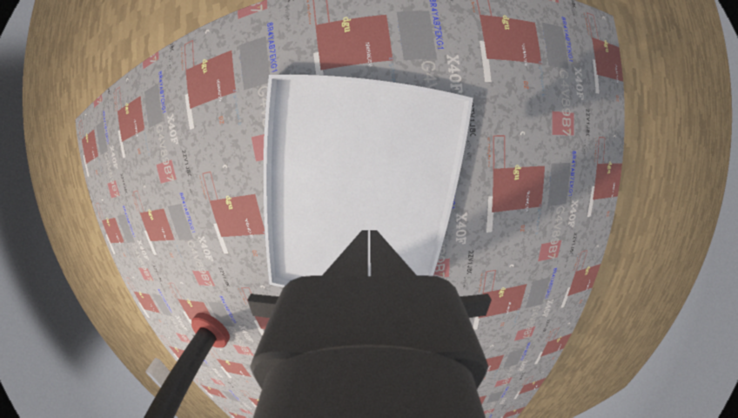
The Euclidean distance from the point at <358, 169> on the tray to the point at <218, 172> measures 19 centimeters.
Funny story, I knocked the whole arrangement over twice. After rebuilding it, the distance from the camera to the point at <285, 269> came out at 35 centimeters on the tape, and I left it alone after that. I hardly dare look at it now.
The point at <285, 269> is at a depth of 35 centimeters.
